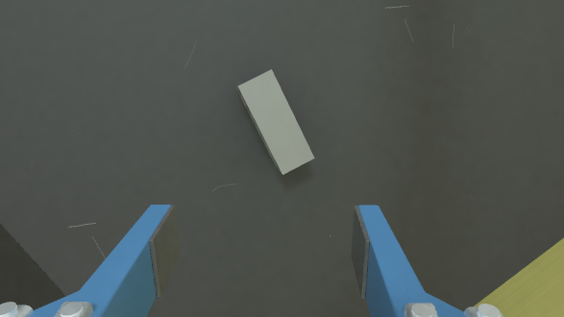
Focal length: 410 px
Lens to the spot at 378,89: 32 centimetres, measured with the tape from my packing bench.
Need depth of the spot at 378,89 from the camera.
32 centimetres.
